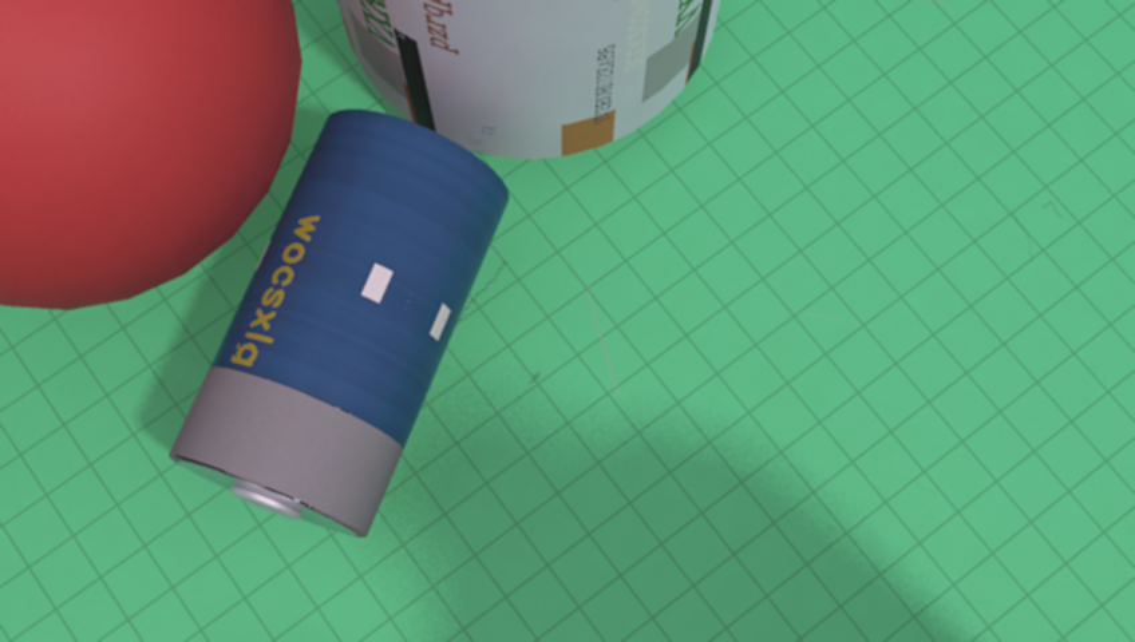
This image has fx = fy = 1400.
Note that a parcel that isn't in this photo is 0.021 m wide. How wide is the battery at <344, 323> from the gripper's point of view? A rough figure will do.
0.03 m
